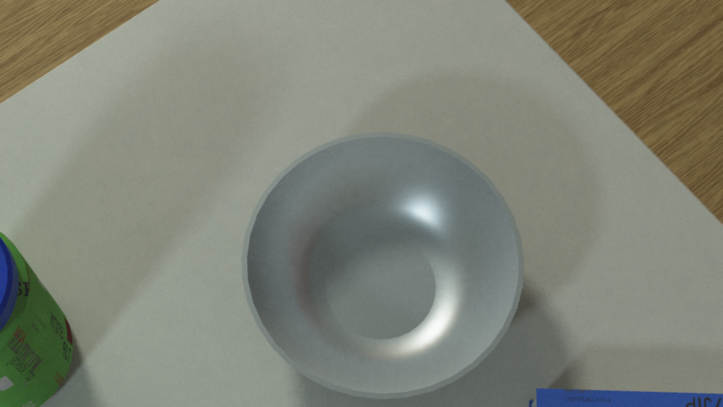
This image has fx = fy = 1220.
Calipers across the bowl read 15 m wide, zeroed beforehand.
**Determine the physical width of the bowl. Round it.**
About 15 cm, going by the photo. Is 15 m a typo?

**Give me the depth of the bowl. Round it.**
Somewhere near 72 cm.

